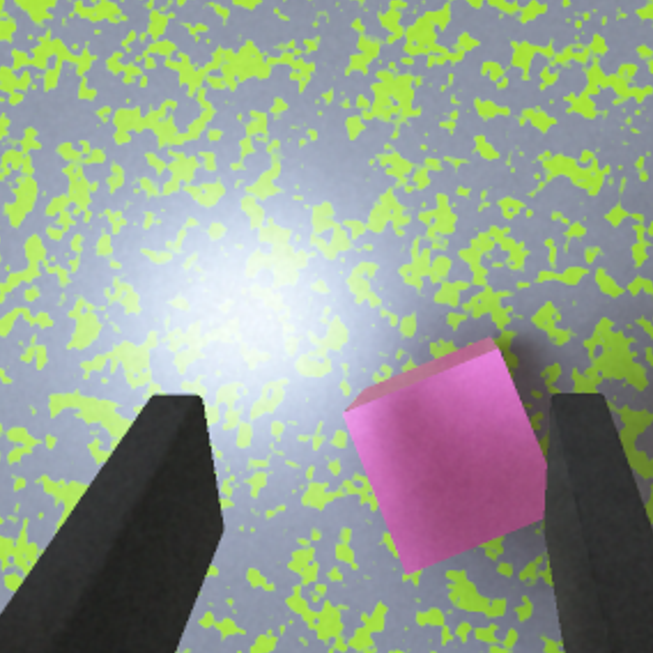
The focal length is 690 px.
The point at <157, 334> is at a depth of 212 mm.
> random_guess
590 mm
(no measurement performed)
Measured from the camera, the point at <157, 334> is 212 mm away.
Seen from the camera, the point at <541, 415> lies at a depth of 193 mm.
